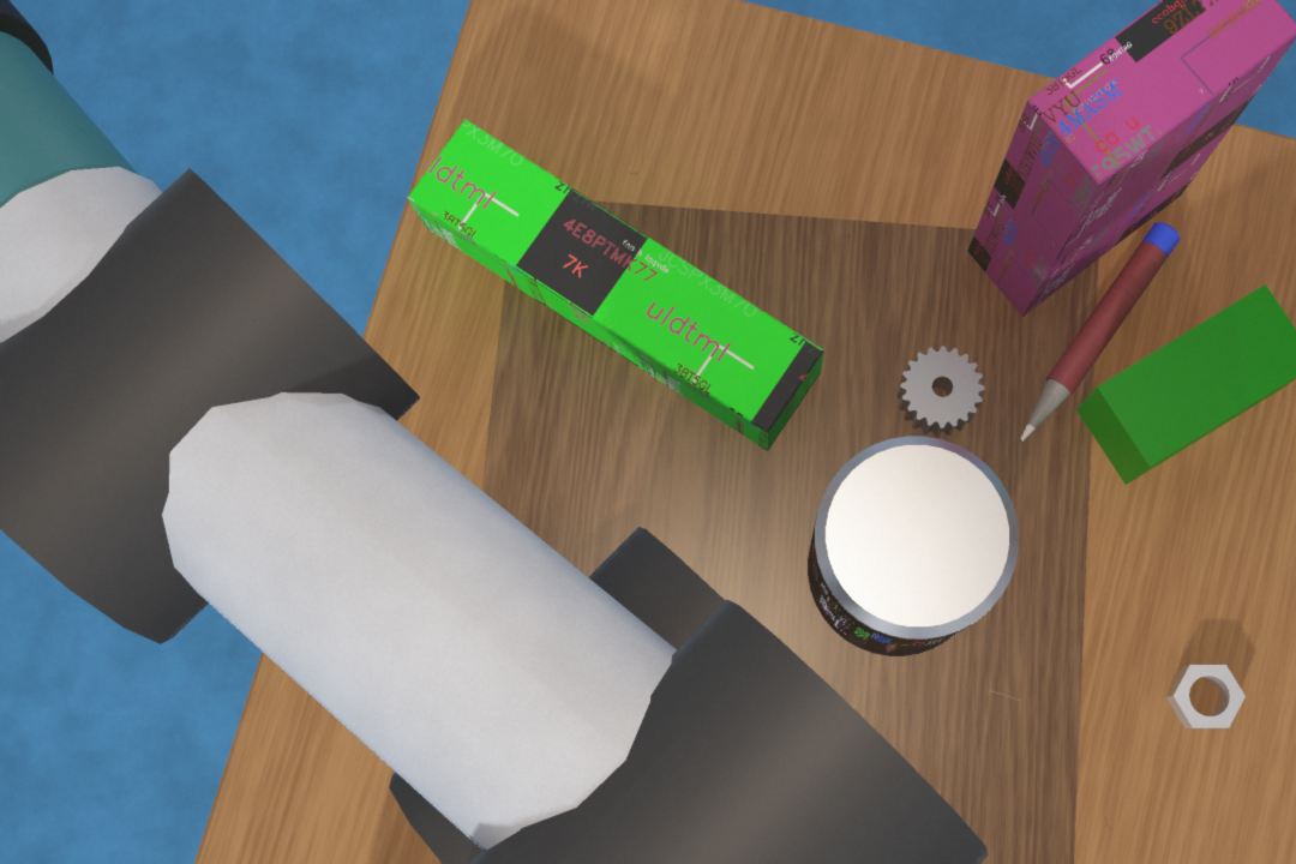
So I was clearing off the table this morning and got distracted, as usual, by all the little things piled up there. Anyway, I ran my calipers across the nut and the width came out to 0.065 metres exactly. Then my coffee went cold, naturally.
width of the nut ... 0.065 metres
